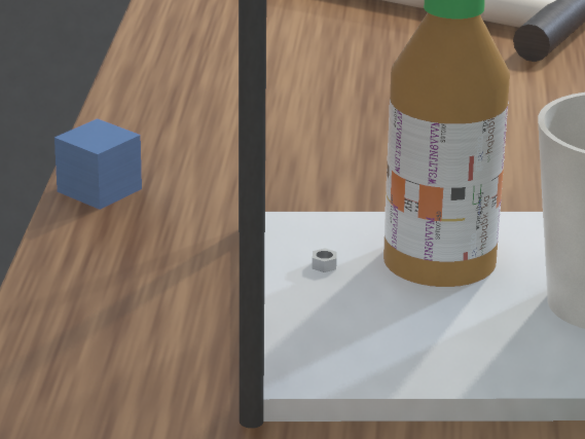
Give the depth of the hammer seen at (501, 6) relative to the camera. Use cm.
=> Approx. 130.7 cm.
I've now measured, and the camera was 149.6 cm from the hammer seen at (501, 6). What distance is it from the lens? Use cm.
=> 149.6 cm.
